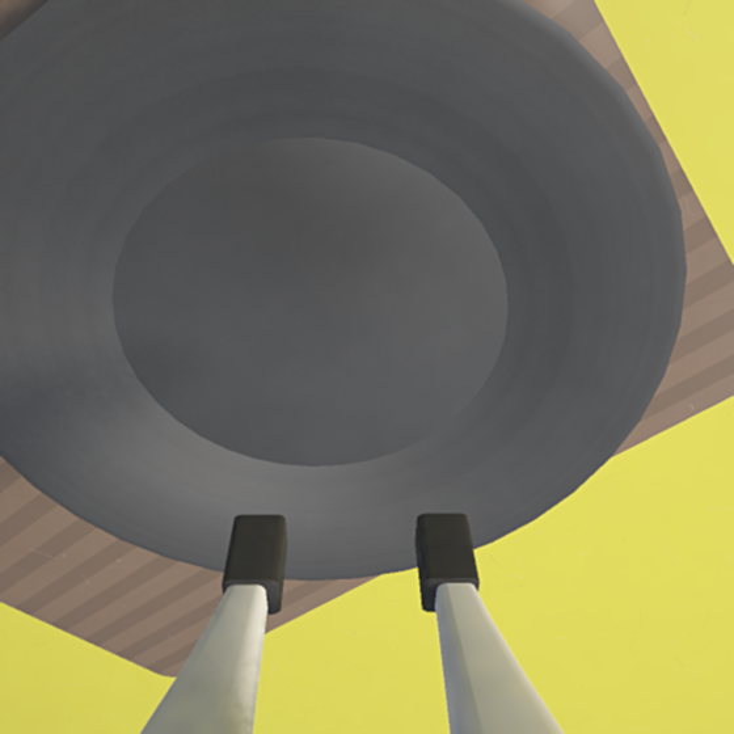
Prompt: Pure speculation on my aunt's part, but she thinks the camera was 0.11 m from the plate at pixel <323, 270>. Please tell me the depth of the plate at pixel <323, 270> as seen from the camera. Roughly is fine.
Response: ~0.2 m.

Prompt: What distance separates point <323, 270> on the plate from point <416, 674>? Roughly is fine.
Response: ~0.26 m.

